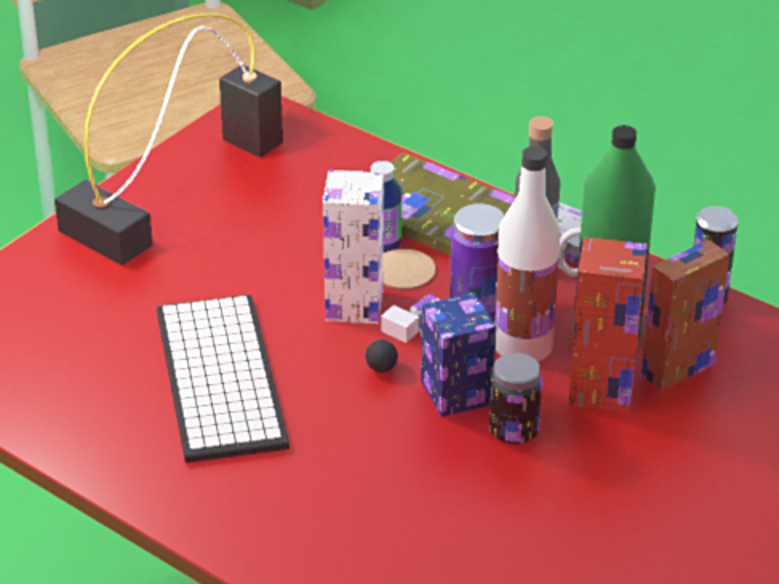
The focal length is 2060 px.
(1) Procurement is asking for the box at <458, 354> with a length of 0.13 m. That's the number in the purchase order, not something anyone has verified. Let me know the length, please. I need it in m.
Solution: Around 0.15 m
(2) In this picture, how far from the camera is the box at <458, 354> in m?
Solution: Around 2.51 m
